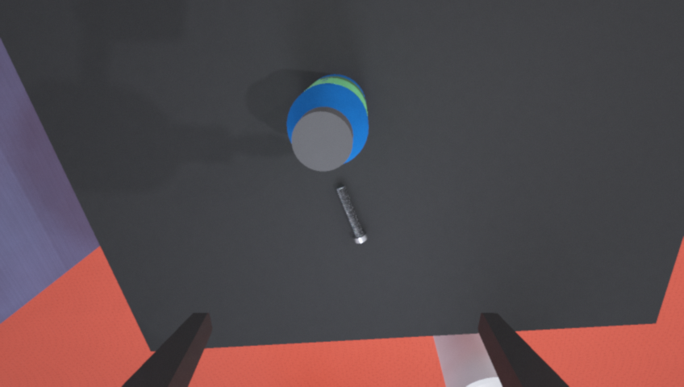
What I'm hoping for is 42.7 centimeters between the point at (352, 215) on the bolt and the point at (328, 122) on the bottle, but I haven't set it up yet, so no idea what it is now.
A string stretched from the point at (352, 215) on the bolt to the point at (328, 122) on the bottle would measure 13.5 centimeters.
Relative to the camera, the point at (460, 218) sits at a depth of 29.2 centimeters.
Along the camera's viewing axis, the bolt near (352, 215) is 28.6 centimeters out.
